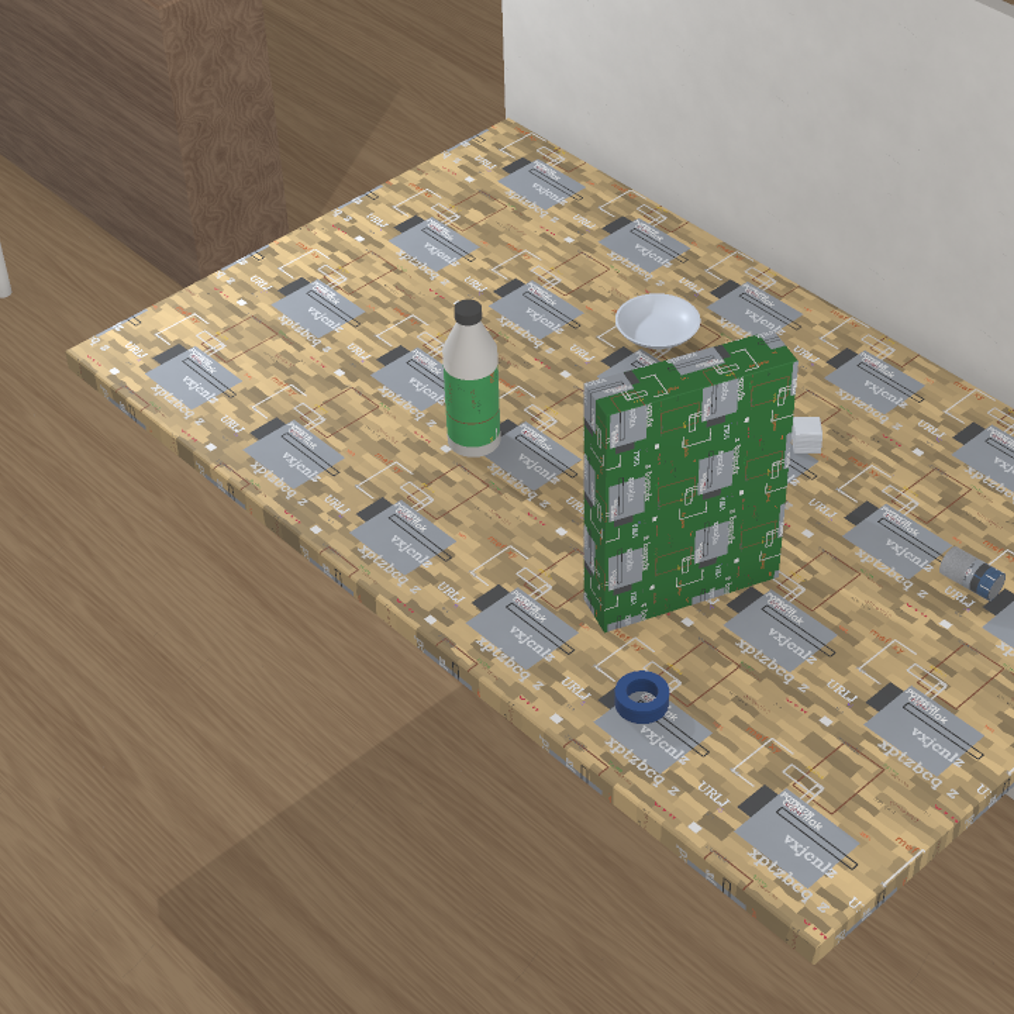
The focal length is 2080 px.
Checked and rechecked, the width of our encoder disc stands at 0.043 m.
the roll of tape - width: 0.05 m
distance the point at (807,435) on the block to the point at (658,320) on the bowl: 0.29 m
